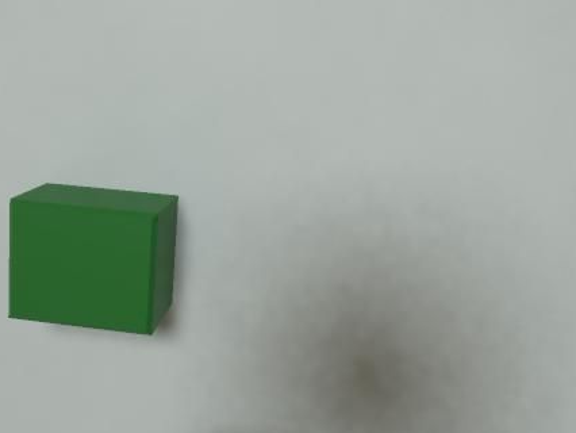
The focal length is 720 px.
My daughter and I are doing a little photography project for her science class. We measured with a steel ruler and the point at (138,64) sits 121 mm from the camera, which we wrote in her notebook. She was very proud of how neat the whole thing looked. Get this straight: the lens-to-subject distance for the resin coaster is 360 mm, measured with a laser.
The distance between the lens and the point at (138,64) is 121 mm.
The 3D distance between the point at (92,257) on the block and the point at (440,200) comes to 58 mm.
